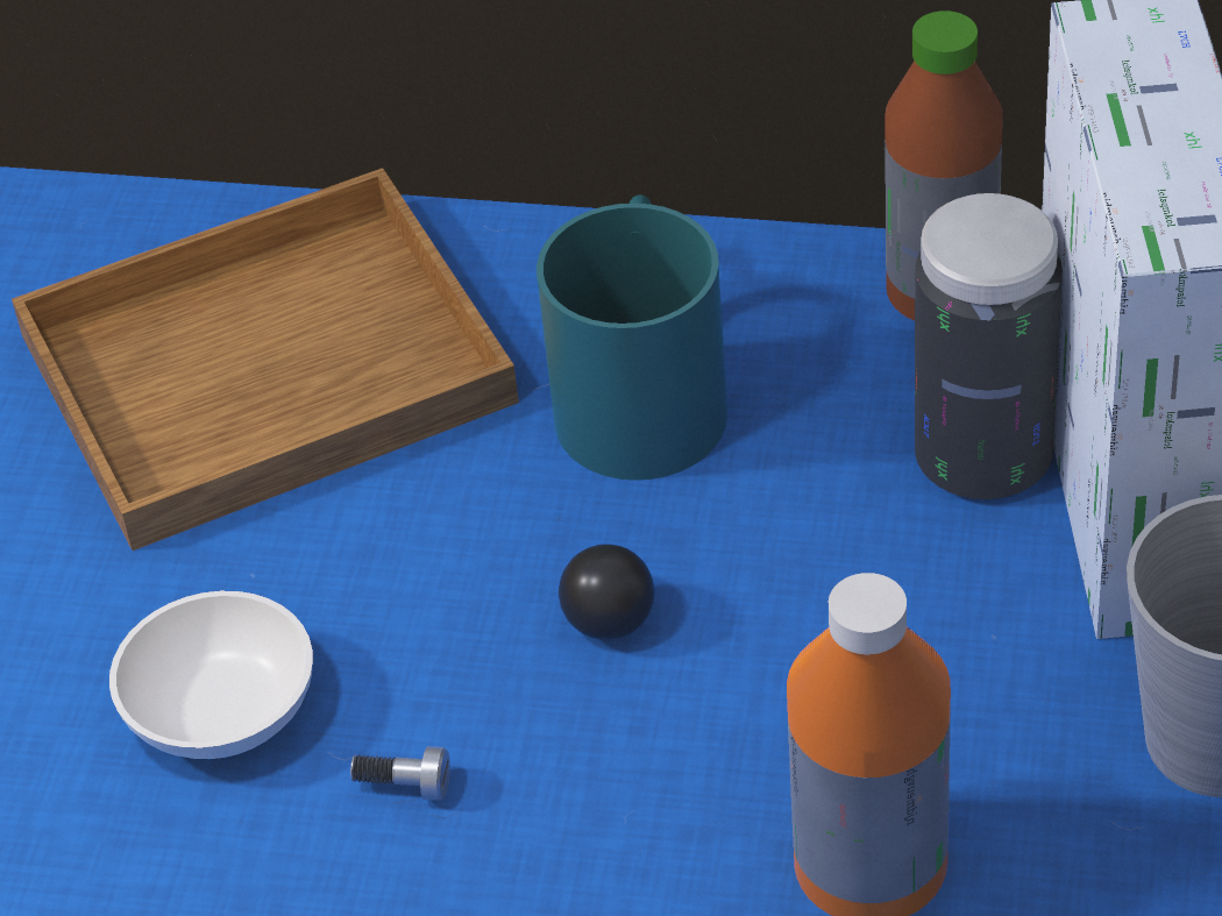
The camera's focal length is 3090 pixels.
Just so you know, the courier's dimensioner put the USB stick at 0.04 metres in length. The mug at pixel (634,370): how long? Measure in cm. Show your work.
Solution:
Distance from the camera ≈ 144.4 cm
Edges: (620, 204), (652, 479)
Apparent span = sqrt((652 - 620)^2 + (479 - 204)^2) = 277 px
True span = distance from the camera * apparent span / focal length = 144.4 * 277 / 3090 = 12.9 cm
